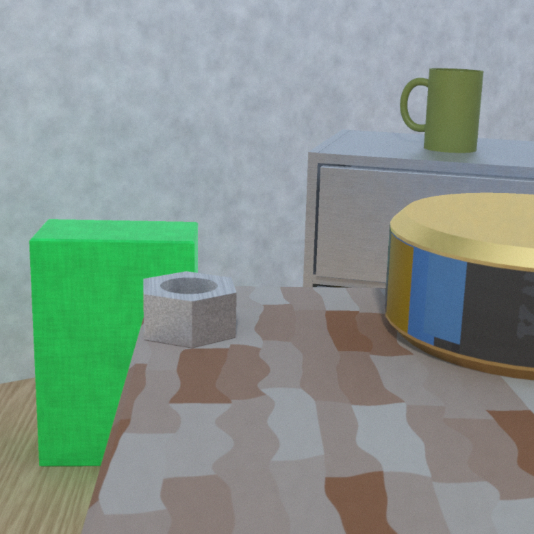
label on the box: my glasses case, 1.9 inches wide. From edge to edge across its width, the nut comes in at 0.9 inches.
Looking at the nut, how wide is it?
0.9 inches.
